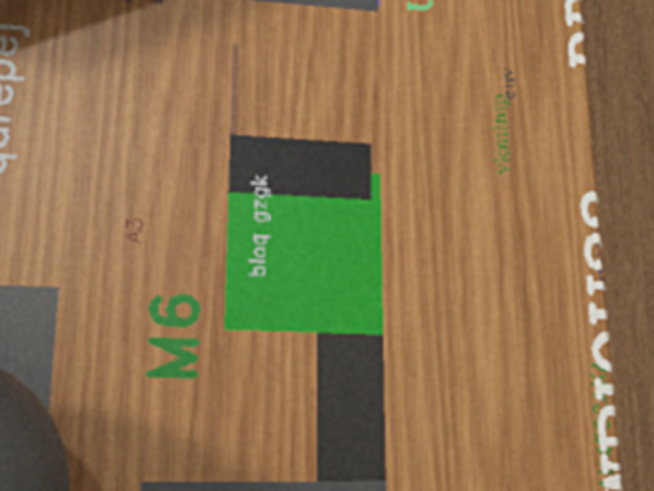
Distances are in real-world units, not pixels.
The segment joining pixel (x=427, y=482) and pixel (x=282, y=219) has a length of 0.088 metres.
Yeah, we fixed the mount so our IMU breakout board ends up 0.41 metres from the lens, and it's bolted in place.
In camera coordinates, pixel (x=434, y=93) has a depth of 0.251 metres.
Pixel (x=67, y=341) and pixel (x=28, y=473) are 0.061 metres apart.
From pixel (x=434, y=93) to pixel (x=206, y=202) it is 0.083 metres.
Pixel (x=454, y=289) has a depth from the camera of 0.236 metres.
